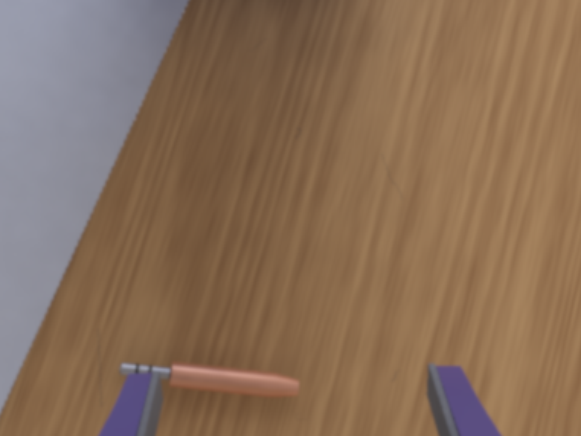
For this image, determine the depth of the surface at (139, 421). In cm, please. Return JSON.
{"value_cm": 13}
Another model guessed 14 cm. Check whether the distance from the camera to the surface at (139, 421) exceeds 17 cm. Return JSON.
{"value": false}
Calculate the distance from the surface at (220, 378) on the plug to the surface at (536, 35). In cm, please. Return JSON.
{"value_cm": 15}
